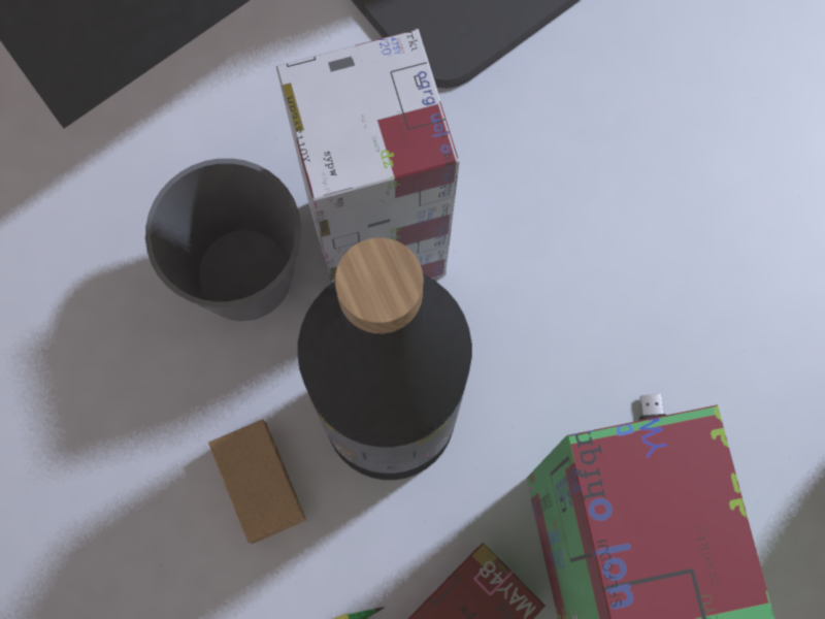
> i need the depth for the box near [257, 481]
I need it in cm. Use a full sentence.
In camera coordinates, the box near [257, 481] has a depth of 67.3cm.
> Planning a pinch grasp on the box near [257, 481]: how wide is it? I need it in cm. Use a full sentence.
The box near [257, 481] has a width of 3.4cm.
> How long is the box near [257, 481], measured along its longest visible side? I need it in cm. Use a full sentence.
The longest visible dimension of the box near [257, 481] is 6.2cm.
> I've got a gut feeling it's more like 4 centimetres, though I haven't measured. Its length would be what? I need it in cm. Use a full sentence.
The overall length of the box near [257, 481] works out to 6.2cm.
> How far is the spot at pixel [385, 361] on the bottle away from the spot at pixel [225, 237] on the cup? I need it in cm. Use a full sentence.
From the spot at pixel [385, 361] on the bottle to the spot at pixel [225, 237] on the cup it is 28.3cm.
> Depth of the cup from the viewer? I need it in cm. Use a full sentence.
The camera sees the cup at a depth of 72.6cm.
